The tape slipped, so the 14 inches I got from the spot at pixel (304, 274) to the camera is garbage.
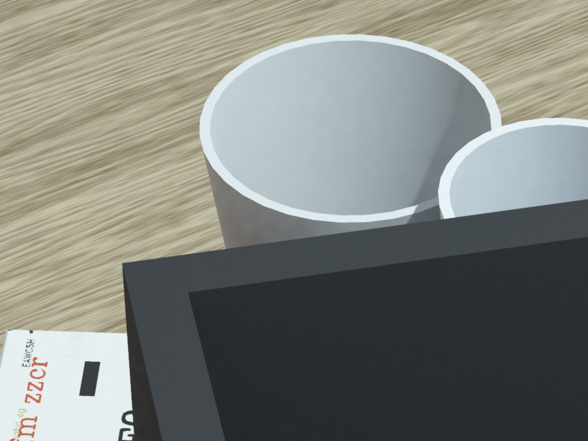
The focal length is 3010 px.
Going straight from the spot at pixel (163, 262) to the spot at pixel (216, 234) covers 53 inches.
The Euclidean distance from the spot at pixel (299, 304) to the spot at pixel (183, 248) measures 52.6 inches.
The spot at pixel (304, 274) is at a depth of 27 inches.
